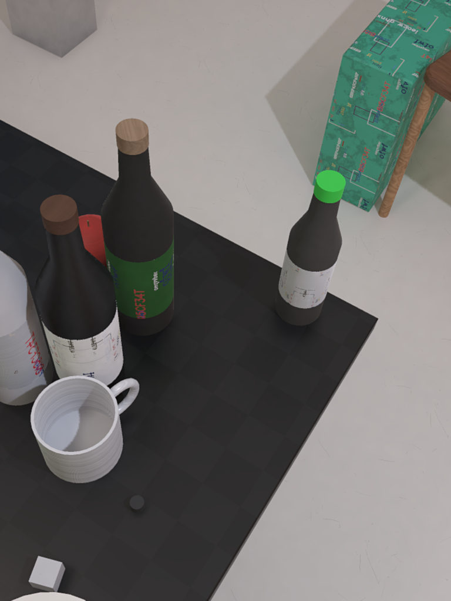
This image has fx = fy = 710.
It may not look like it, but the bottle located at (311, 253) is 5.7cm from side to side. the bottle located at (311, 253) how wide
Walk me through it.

True size ~ 5.7 cm (given)
No estimate is needed, so the answer is 5.7 cm.
